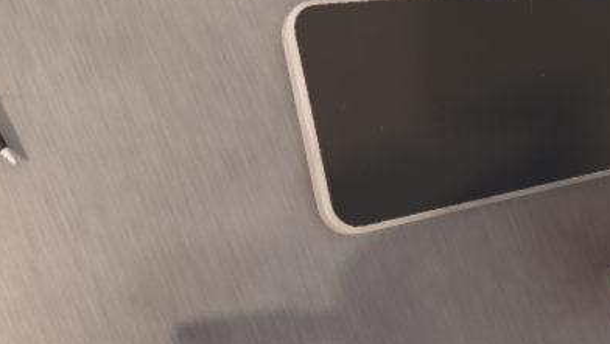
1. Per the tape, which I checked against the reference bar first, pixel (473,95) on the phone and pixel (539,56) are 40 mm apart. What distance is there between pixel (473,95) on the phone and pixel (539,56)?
40 mm
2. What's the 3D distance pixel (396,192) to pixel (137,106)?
99 mm
